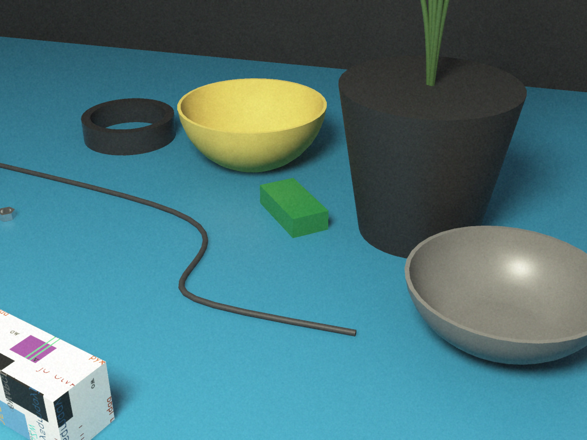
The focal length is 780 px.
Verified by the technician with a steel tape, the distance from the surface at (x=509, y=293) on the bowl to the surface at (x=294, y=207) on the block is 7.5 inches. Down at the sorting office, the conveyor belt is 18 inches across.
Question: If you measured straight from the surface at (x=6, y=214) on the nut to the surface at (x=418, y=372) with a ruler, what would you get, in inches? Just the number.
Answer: 15

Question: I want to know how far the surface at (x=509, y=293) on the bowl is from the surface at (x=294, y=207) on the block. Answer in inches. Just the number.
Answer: 7.5

